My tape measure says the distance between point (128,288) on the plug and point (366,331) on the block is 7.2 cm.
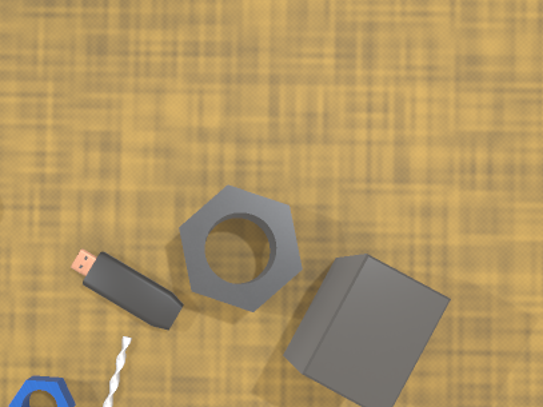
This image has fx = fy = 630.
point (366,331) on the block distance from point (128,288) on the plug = 7.2 cm
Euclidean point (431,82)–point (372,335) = 9 cm
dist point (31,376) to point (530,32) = 19 cm
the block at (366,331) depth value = 16 cm
